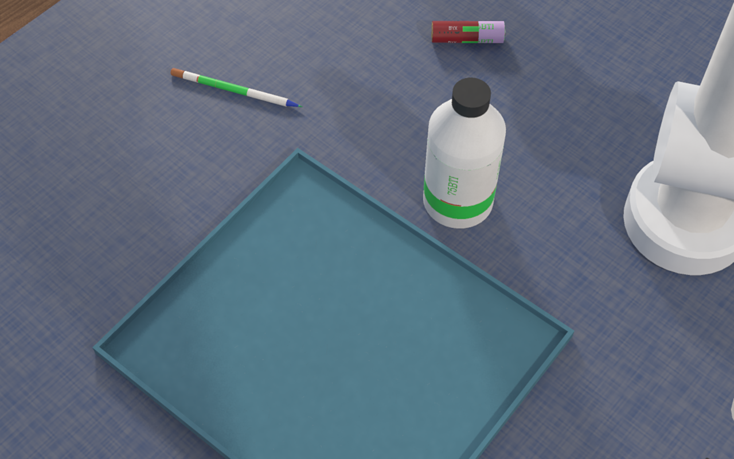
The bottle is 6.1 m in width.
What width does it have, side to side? 6.1 m can't be right. It looks like about 6.1 centimetres.
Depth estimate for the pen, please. 104 centimetres
